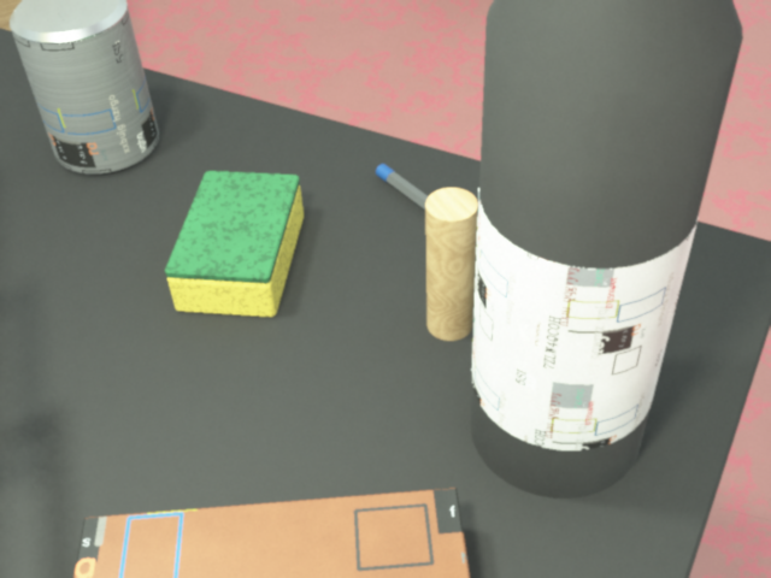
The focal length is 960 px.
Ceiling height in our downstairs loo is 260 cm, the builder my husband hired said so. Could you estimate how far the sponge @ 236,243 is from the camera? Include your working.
Real size ≈ 7.0 cm
Endpoints: (178, 239), (295, 246)
Size in the image = sqrt((295 - 178)^2 + (246 - 239)^2) = 117 px
Depth = focal length * real size / size in the image = 960 * 7.0 / 117 = 57.4 cm
